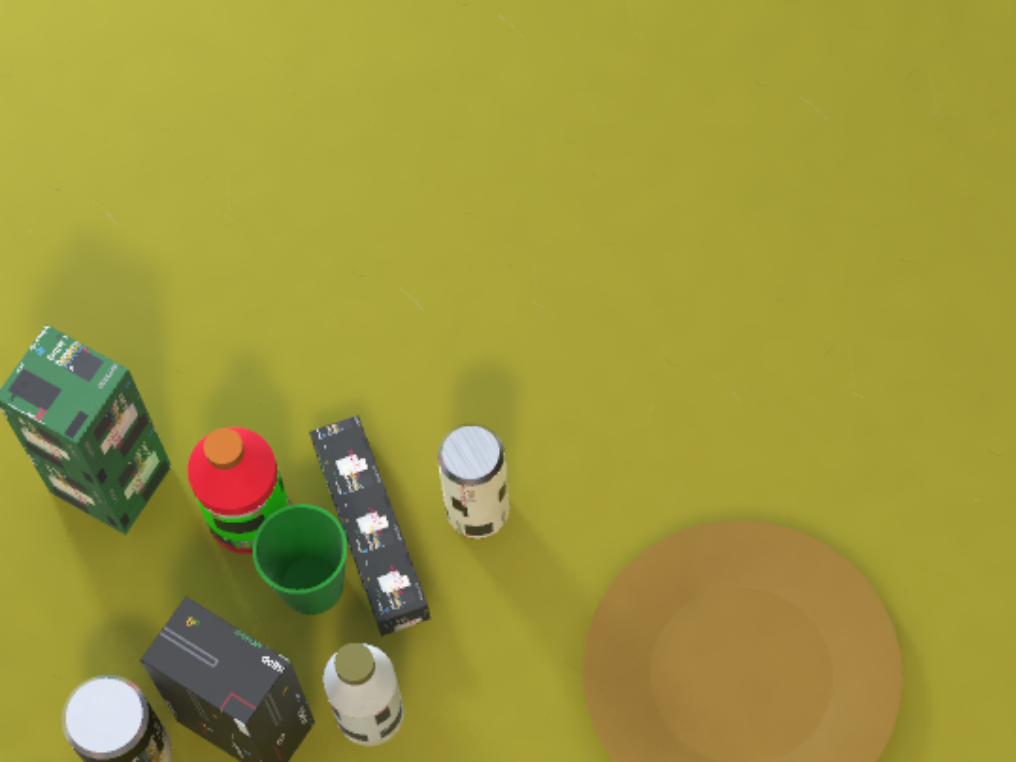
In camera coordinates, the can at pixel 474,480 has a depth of 1.93 metres.
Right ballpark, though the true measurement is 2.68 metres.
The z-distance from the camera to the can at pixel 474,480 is 2.68 metres.
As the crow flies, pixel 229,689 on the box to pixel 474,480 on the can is 0.36 metres.
